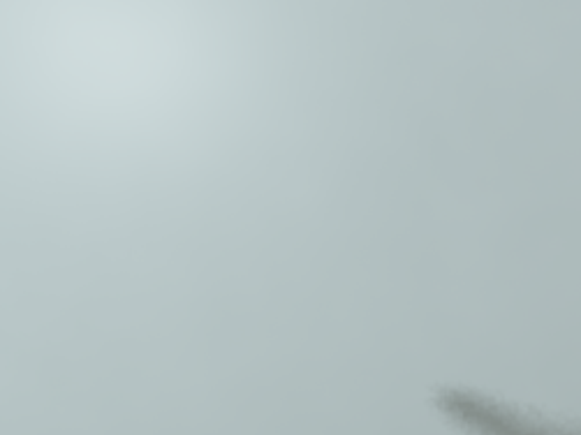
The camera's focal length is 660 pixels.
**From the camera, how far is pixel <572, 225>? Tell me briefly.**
It's roughly 228 millimeters from the lens.

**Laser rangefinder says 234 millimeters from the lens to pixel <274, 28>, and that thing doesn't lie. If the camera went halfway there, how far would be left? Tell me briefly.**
Going by the figure you gave, it's 117 millimeters.

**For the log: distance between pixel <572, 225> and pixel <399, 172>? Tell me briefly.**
I get 66 millimeters.

